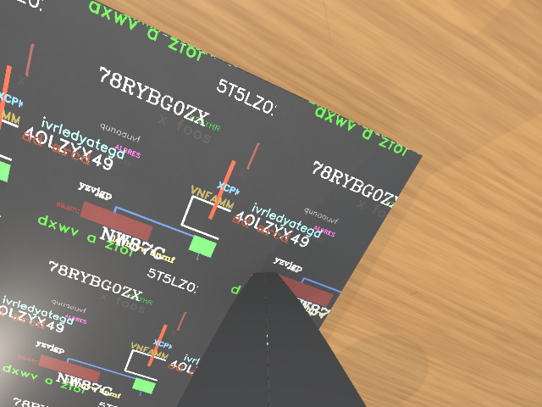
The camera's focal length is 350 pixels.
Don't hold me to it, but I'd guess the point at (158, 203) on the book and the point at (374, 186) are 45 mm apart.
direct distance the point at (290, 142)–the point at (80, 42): 52 mm.
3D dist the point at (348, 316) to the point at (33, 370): 106 mm.
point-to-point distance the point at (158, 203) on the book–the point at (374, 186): 56 mm.
